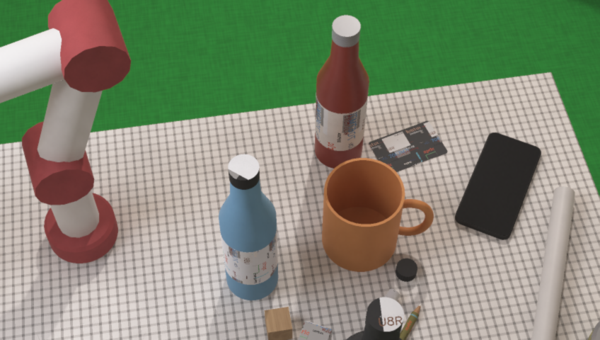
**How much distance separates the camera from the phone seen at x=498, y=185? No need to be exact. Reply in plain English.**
The range from the camera to the phone seen at x=498, y=185 is 47 inches.

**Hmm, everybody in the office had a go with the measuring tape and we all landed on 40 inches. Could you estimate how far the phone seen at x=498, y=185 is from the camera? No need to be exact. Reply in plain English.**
The camera is separated from the phone seen at x=498, y=185 by 40 inches.

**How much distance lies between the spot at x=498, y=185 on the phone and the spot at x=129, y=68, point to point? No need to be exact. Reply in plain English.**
The Euclidean distance from the spot at x=498, y=185 on the phone to the spot at x=129, y=68 measures 17 inches.

